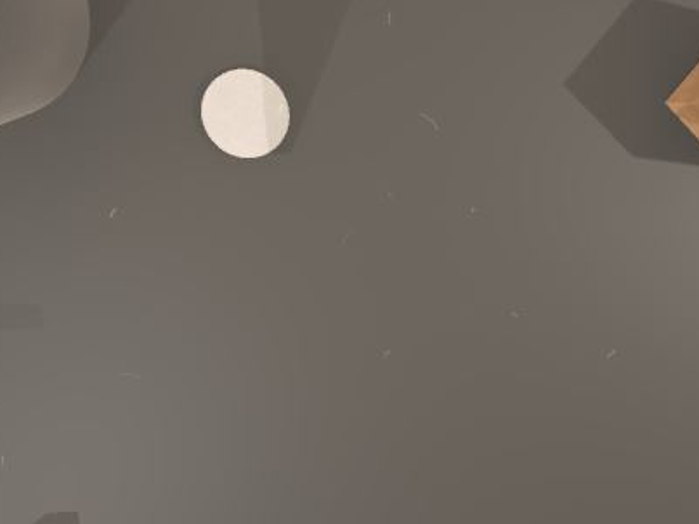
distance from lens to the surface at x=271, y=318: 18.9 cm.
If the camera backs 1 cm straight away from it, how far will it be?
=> 19.9 cm
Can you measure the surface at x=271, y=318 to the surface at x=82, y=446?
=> 6.5 cm
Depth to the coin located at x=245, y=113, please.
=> 17.4 cm
